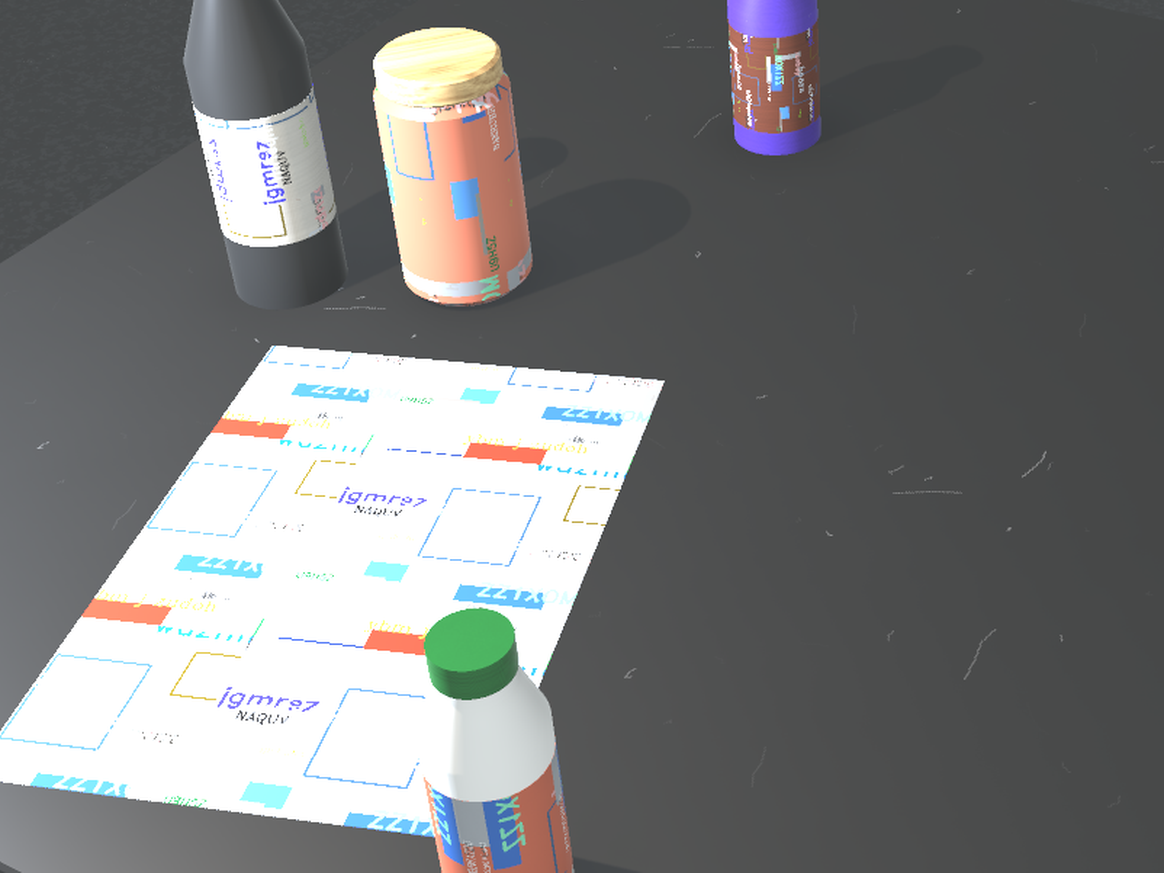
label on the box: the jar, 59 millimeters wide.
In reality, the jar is 59 millimeters wide.
